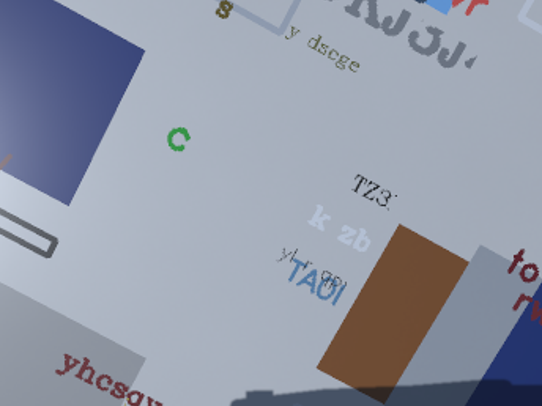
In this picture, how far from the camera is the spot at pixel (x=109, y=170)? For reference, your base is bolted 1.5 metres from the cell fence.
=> It's about 0.16 metres away.
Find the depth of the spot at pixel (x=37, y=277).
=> It's roughly 0.16 metres from the lens.
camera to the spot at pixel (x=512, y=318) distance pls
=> Approximately 0.16 metres.
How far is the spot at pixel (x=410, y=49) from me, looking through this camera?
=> Estimated at 0.15 metres.
